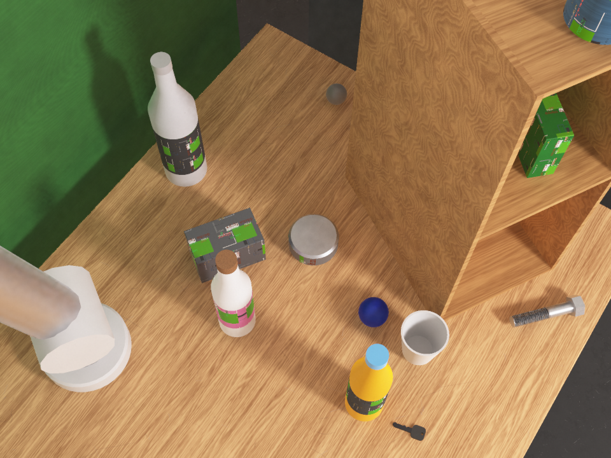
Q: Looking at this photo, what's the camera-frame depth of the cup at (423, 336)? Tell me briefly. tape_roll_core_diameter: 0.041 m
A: Roughly 1.28 m.
